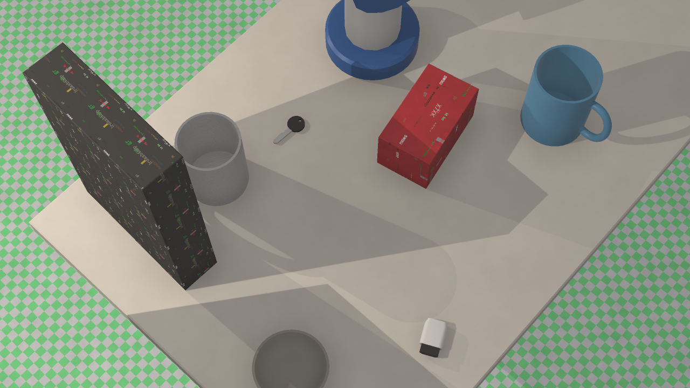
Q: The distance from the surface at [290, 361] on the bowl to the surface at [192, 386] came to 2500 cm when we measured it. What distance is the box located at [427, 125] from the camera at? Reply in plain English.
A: Estimated at 122.4 cm.
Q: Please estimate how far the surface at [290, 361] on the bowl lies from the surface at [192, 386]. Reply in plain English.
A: 2500 cm can't be right. It looks like about 79.8 cm.
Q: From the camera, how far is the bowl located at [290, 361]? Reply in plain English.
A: 116.5 cm, roughly.
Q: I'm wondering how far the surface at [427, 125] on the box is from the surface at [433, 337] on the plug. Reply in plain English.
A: I get 25.4 cm.
